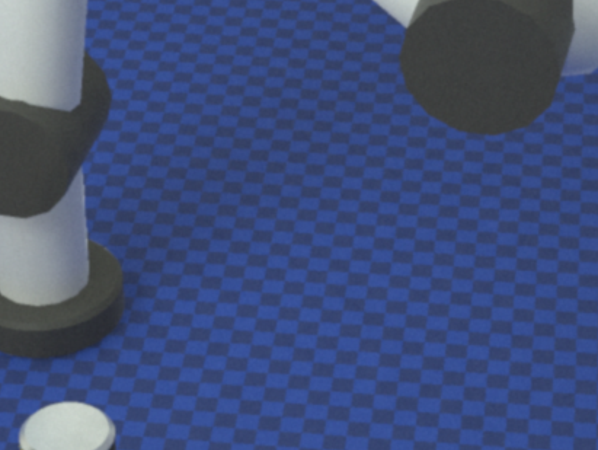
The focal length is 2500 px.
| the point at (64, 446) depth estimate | 1.7 metres |
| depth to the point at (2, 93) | 1.86 metres |
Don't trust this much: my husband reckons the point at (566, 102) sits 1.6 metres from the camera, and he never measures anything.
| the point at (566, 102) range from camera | 2.26 metres |
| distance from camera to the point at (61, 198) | 1.92 metres |
